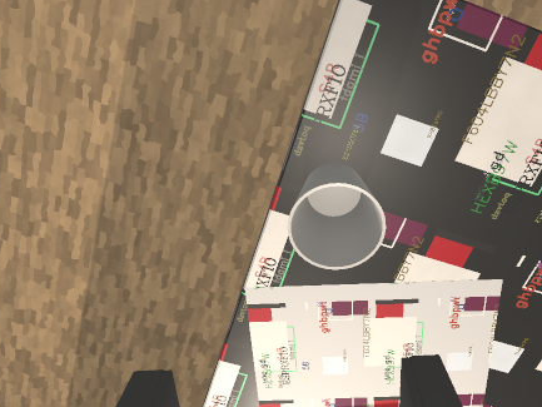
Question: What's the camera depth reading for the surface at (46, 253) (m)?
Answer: 1.583

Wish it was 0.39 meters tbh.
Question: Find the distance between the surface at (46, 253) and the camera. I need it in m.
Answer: 1.583

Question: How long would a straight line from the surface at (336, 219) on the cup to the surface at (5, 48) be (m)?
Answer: 1.133

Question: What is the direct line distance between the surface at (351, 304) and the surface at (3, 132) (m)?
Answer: 1.187

